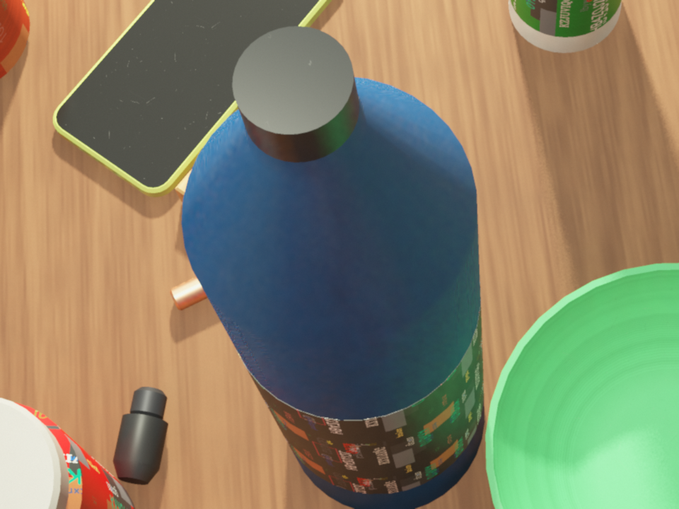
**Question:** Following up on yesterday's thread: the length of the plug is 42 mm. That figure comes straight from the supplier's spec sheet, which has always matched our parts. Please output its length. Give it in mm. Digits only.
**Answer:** 42

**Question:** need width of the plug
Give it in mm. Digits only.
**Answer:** 21

